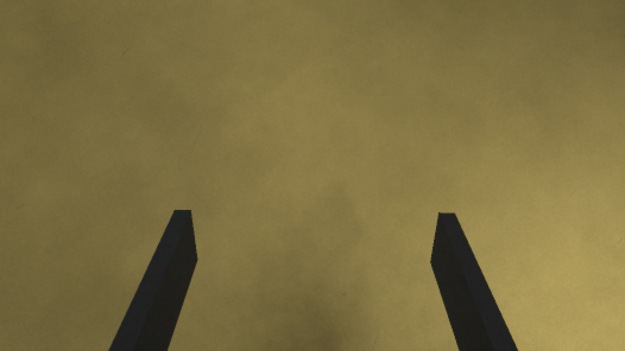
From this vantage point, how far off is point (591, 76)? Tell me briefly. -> The camera is 0.194m from point (591, 76).
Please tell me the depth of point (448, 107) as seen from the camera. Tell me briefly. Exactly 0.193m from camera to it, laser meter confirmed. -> No need to estimate: it's 0.193m.
